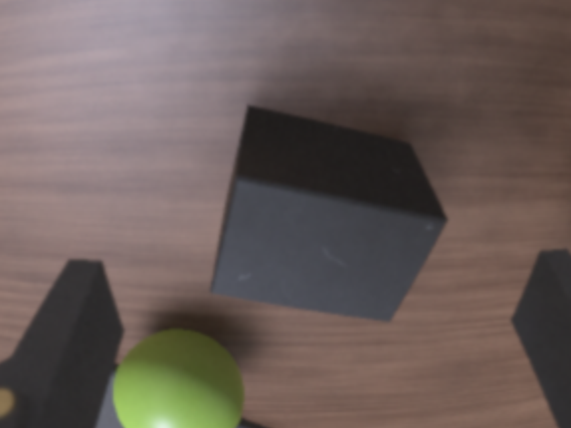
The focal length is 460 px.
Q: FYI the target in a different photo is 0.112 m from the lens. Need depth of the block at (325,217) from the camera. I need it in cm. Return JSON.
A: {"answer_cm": 10.9}
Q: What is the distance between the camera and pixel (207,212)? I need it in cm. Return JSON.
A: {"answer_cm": 16}
